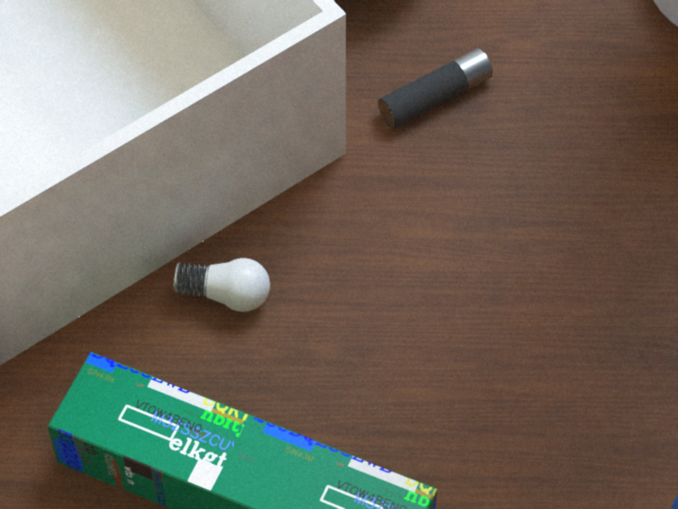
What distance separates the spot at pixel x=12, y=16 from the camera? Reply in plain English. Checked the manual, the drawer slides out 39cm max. The z-distance from the camera to the spot at pixel x=12, y=16 is 113.1cm.
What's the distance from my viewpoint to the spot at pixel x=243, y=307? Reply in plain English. The z-distance from the camera to the spot at pixel x=243, y=307 is 101.5cm.
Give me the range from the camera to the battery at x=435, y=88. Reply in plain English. The range from the camera to the battery at x=435, y=88 is 108.5cm.
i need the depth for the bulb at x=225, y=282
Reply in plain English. The distance from the camera to the bulb at x=225, y=282 is 101.1cm.
